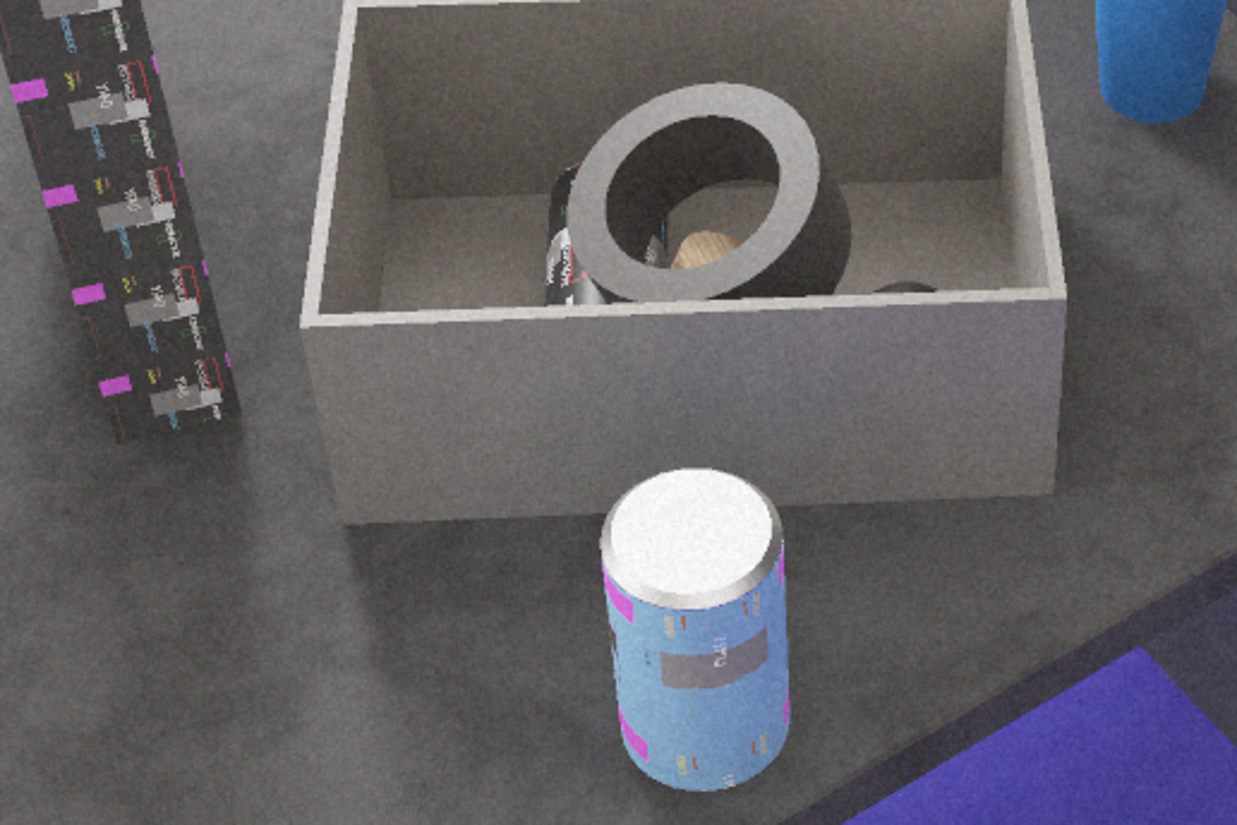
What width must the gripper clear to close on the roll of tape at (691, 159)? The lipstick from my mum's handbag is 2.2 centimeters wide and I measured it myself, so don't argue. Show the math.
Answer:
Depth: about 112.7 cm
Edges: (568, 197), (838, 187)
Size in pixels = sqrt((838 - 568)^2 + (197 - 187)^2) = 270 px
Focal length: about 2730 px
True size = depth * size in pixels / focal length = 112.7 * 270 / 2730 = 11.1 cm
